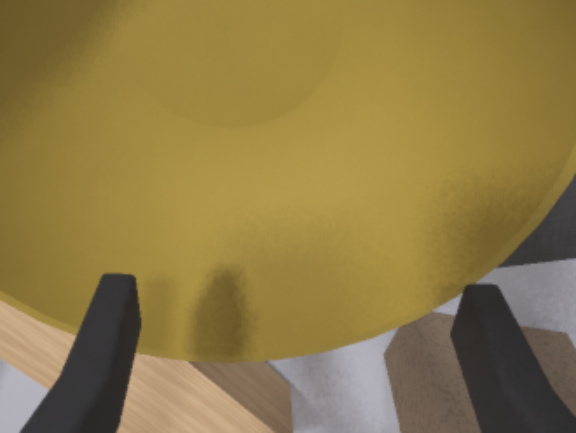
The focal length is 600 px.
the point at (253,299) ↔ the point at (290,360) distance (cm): 9.1
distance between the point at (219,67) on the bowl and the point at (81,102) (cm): 3.9
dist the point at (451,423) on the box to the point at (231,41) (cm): 13.9
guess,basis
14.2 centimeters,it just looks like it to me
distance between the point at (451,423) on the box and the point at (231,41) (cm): 13.9
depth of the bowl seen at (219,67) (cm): 16.1
